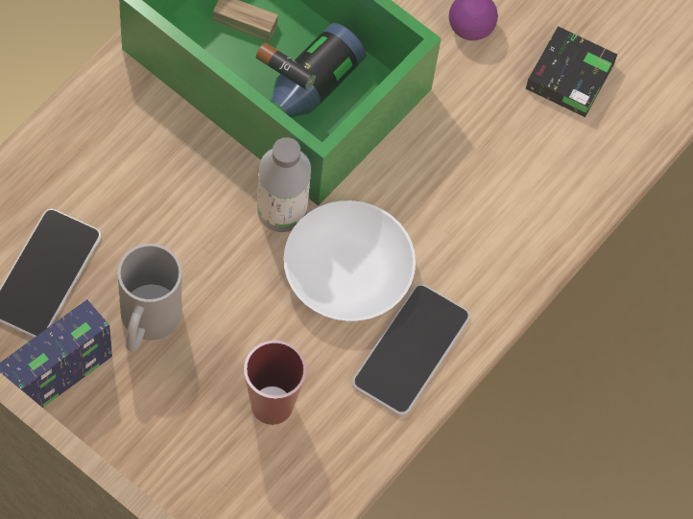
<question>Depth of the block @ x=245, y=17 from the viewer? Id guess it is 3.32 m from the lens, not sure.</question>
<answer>The camera sees the block @ x=245, y=17 at a depth of 2.73 m.</answer>
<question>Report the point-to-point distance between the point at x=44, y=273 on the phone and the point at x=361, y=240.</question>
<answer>Straight-line distance, the point at x=44, y=273 on the phone to the point at x=361, y=240: 0.35 m.</answer>
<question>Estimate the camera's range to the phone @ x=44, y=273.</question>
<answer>Along the camera's viewing axis, the phone @ x=44, y=273 is 2.61 m out.</answer>
